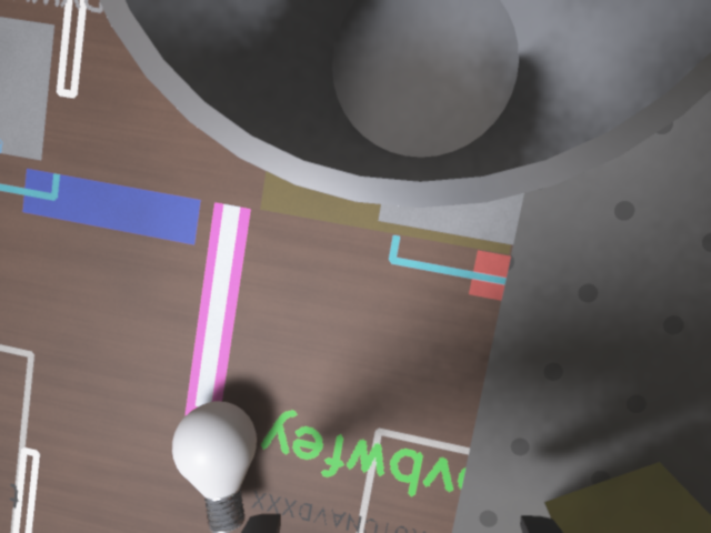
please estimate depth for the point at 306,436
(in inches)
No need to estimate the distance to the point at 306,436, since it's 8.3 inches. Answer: 8.3 inches
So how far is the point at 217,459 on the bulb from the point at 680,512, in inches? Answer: 6.1 inches
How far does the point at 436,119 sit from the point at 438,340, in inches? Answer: 3.2 inches
